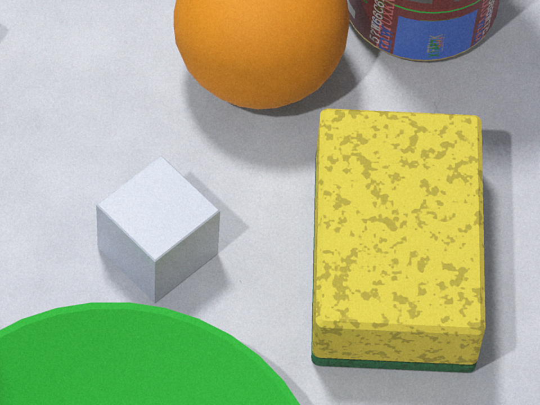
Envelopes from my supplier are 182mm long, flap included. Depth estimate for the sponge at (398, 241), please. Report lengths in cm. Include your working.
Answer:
Physical span ≈ 10.3 cm
Edges: (397, 369), (403, 111)
Span in the image = √((403 − 397)² + (369 − 111)²) = 258 px
Focal length ≈ 2530 px
Depth = focal length × physical span / span in the image = 2530 × 10.3 / 258 = 101.0 cm
